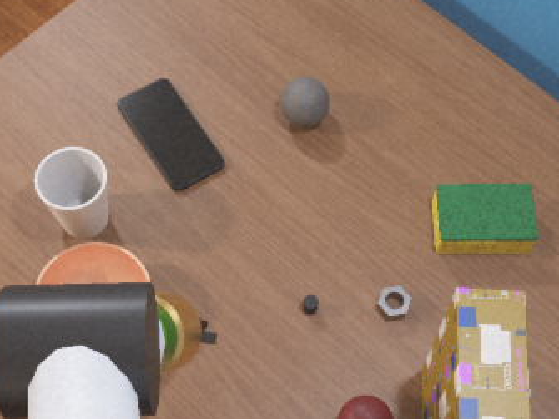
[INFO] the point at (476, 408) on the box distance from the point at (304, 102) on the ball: 45.4 centimeters
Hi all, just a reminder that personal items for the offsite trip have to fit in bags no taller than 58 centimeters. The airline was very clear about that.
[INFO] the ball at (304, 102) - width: 5.4 centimeters
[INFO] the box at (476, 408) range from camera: 79.9 centimeters
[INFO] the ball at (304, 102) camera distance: 110.3 centimeters
